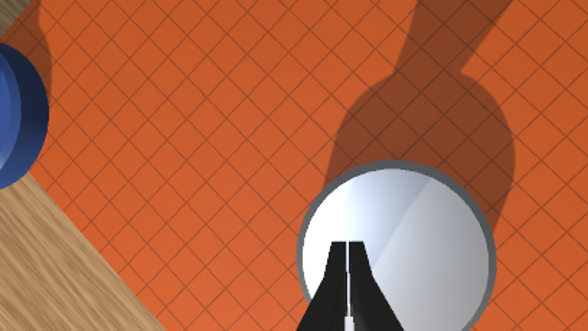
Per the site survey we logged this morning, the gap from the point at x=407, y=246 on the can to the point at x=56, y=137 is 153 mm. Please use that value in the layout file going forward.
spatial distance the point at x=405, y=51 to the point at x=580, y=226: 89 mm
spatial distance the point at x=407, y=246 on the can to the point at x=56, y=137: 153 mm
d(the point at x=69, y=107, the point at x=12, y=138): 23 mm
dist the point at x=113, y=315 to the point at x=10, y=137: 82 mm
